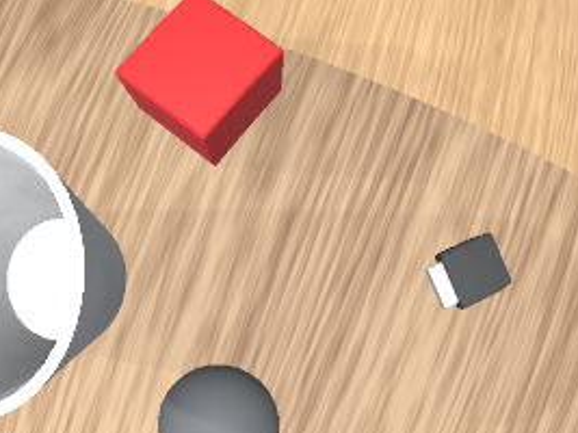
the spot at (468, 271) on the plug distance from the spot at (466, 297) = 1 cm
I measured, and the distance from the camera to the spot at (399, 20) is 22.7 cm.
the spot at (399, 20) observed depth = 22.7 cm
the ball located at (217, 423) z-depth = 16.2 cm
